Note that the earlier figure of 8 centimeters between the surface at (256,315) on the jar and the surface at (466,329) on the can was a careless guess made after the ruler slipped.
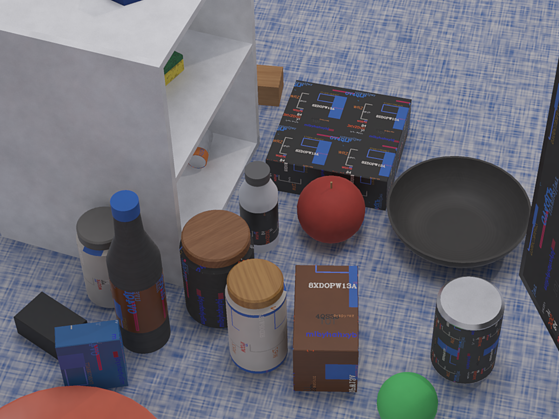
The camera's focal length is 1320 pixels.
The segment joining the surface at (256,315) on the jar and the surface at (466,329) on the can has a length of 23 centimeters.
